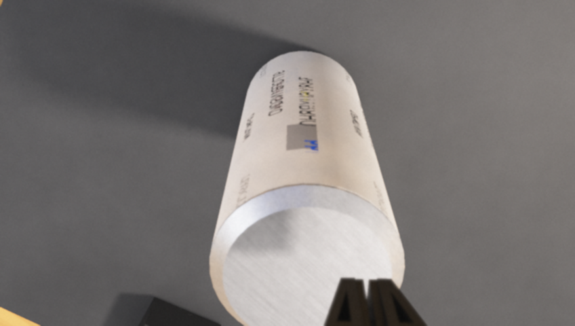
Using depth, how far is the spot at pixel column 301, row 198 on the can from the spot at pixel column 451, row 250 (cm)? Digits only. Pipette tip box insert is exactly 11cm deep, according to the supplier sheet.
19.1

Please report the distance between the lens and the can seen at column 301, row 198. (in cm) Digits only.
14

